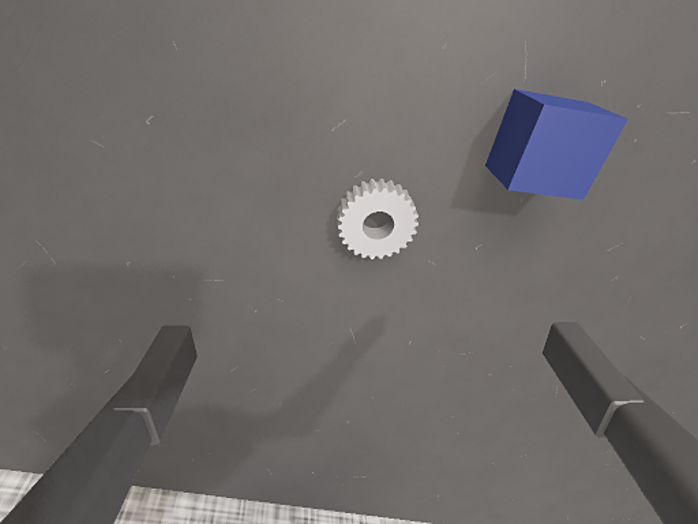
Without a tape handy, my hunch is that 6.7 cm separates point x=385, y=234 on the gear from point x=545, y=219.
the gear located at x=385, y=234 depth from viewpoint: 17.5 cm
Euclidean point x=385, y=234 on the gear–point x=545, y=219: 7.8 cm
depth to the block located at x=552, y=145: 13.9 cm
